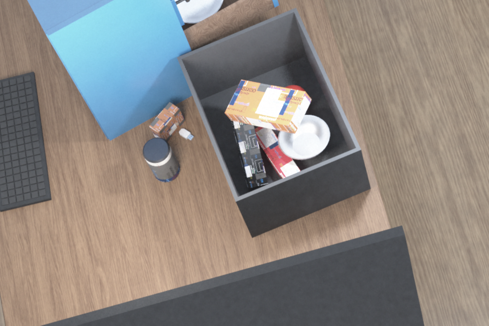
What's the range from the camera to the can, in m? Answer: 3.66 meters
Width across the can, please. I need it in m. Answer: 0.06 meters
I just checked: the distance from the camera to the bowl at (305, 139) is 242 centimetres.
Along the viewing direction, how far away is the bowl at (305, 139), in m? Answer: 2.42 meters
